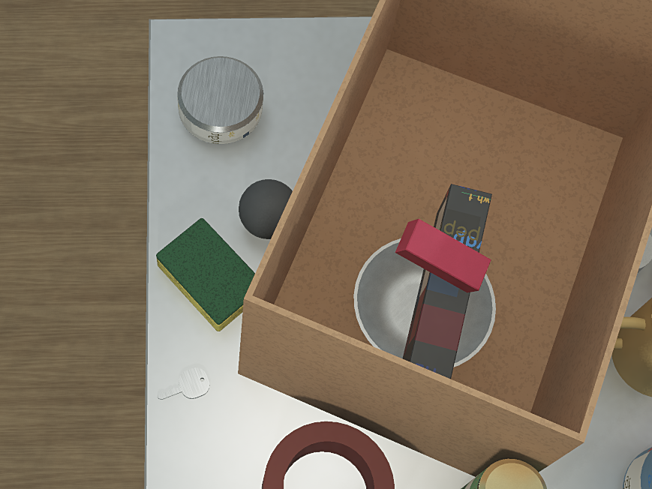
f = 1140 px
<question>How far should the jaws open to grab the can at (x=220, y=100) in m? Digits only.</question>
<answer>0.083</answer>
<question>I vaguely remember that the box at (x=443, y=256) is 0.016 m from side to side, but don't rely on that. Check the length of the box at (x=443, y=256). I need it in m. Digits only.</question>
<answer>0.075</answer>
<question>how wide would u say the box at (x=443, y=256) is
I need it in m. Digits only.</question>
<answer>0.033</answer>
